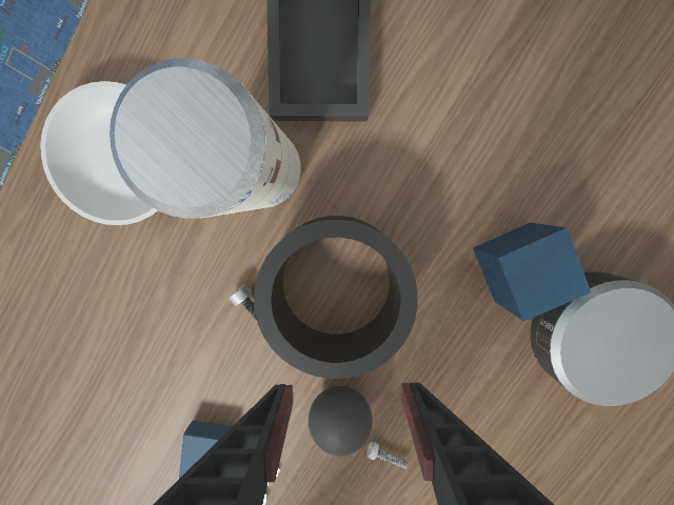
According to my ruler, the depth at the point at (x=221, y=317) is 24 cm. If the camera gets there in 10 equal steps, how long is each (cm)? 2.4 centimeters
